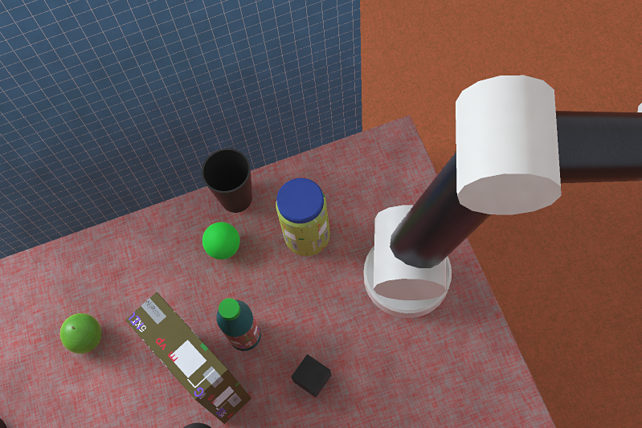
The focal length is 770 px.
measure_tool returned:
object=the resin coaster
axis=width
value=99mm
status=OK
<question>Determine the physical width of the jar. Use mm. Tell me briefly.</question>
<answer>71mm</answer>
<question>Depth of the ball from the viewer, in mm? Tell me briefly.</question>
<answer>Roughly 1251mm.</answer>
